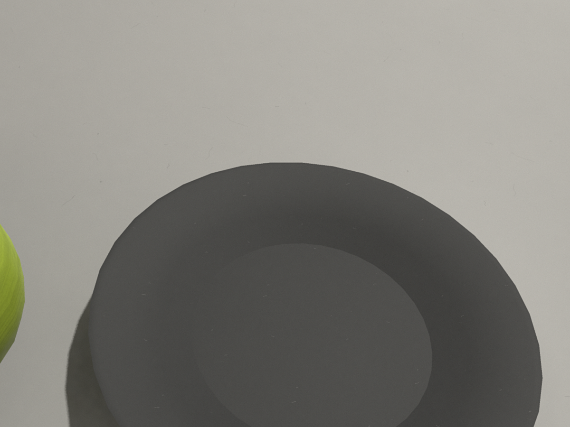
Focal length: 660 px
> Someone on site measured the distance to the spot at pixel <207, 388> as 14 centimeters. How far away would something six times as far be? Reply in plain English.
That comes to 84 centimeters.
